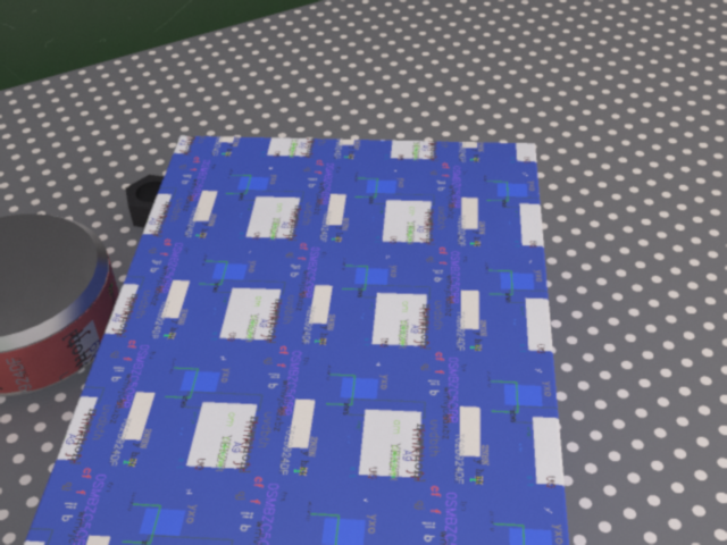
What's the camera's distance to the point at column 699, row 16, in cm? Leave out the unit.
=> 60.5
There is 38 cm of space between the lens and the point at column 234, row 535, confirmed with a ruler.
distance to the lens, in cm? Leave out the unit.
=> 38
